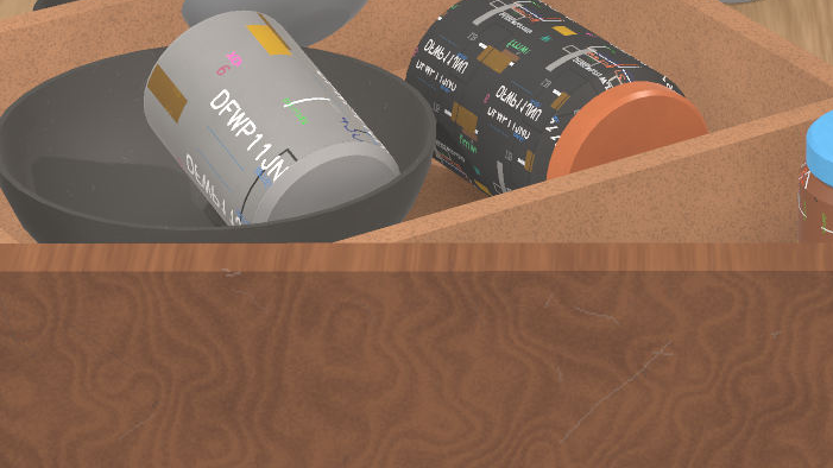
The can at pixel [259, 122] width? 0.07 m.
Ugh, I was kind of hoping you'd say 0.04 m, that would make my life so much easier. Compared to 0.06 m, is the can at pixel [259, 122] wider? Yes.
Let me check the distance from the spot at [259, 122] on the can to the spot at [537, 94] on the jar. 0.13 m.
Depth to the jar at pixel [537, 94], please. 1.82 m.
